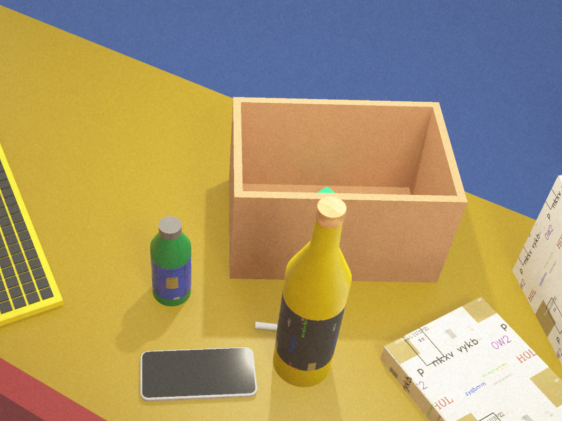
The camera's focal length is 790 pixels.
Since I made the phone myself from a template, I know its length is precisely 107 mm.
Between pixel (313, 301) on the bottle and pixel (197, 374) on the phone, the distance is 159 mm.
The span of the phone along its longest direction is 107 mm.
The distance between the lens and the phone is 736 mm.
